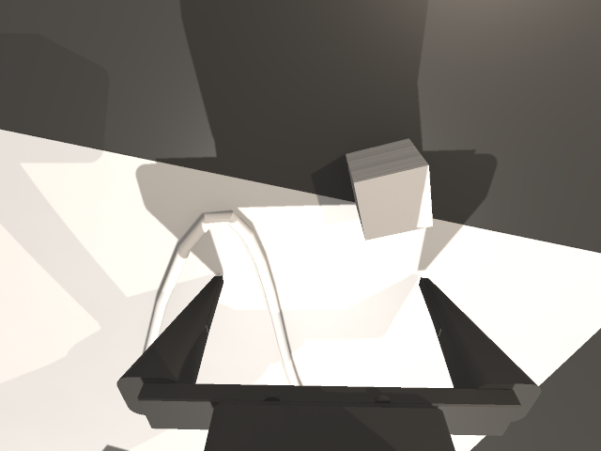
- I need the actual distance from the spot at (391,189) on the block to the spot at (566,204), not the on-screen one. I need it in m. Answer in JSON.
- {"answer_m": 0.09}
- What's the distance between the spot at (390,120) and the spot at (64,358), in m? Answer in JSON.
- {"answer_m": 0.223}
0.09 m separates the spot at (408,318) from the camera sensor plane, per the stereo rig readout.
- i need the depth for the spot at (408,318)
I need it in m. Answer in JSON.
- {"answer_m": 0.09}
